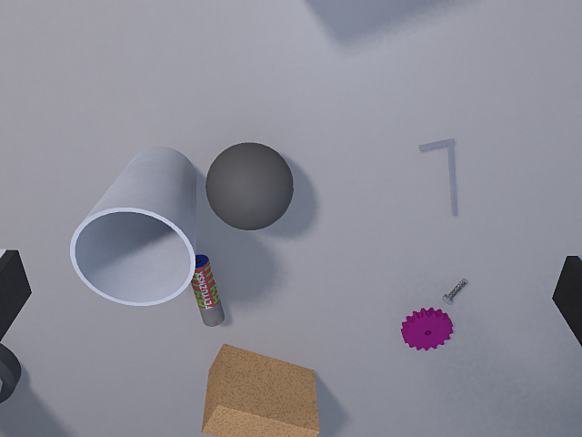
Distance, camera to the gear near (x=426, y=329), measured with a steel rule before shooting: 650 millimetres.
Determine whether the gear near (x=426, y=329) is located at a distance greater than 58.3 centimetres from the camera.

yep

